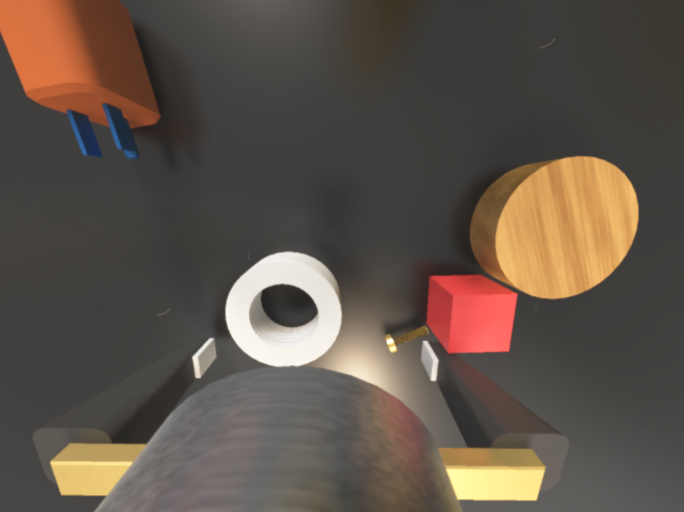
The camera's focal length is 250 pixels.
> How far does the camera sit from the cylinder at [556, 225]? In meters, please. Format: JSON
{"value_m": 0.107}
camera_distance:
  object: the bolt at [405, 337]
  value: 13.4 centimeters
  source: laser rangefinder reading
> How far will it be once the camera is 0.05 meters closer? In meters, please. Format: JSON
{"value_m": 0.084}
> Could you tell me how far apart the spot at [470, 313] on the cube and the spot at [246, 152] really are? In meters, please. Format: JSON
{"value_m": 0.124}
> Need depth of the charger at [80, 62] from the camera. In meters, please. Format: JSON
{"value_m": 0.077}
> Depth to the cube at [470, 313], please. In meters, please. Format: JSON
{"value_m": 0.108}
